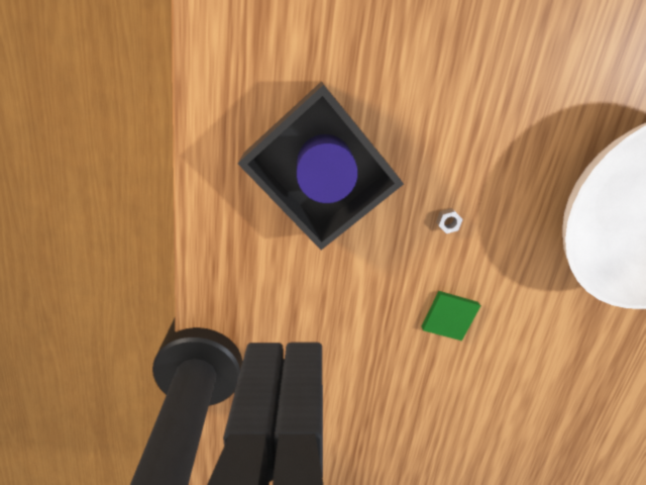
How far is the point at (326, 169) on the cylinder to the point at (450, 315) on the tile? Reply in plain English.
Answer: The point at (326, 169) on the cylinder and the point at (450, 315) on the tile are 21 cm apart.
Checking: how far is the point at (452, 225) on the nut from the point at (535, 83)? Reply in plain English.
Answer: A string stretched from the point at (452, 225) on the nut to the point at (535, 83) would measure 13.7 cm.
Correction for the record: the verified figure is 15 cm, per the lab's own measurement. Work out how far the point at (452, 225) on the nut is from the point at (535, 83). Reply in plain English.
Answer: As the crow flies, the point at (452, 225) on the nut to the point at (535, 83) is 15 cm.
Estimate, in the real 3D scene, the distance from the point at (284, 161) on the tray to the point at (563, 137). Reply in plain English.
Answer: Between the point at (284, 161) on the tray and the point at (563, 137), the distance is 27 cm.
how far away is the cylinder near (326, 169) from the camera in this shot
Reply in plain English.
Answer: In camera coordinates, the cylinder near (326, 169) has a depth of 37.8 cm.
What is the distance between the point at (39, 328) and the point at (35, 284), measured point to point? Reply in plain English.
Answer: A straight line from the point at (39, 328) to the point at (35, 284) would be 16.8 cm long.
